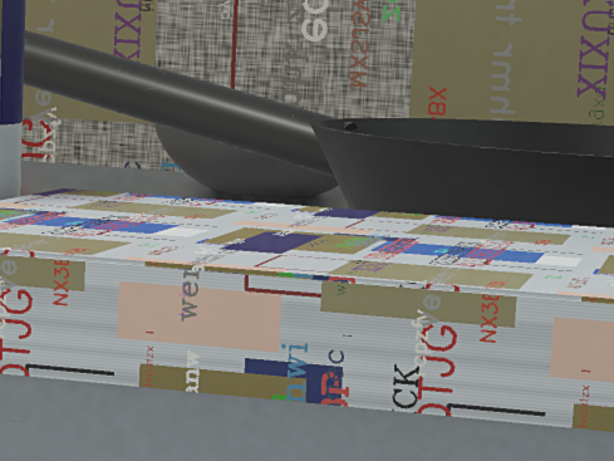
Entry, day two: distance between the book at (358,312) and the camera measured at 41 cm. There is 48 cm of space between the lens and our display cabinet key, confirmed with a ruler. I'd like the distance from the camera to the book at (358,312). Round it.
41 cm
